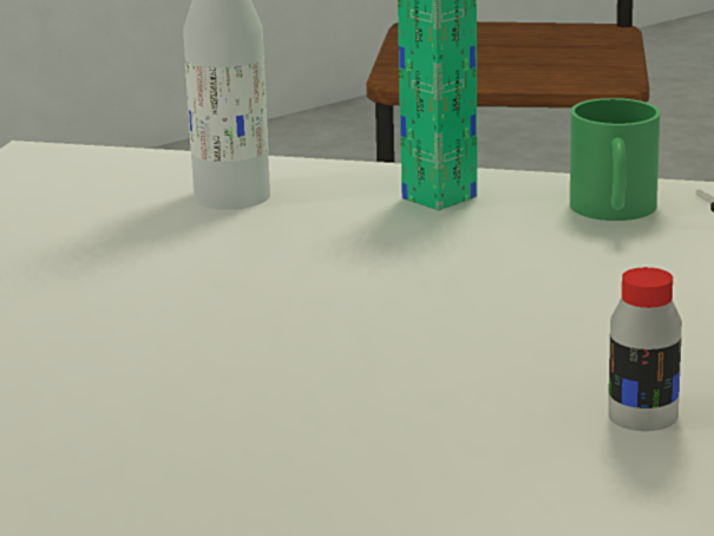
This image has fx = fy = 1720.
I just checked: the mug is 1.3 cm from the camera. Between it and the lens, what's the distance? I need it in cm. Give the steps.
1.3 cm can't be right, so I'll go by the picture.
Physical size ≈ 6.8 cm
Edge pixels: (570, 158), (657, 160)
Apparent size = sqrt((657 - 570)^2 + (160 - 158)^2) = 87 px
Depth = focal length * physical size / apparent size = 1720 * 6.8 / 87 = 134.4 cm
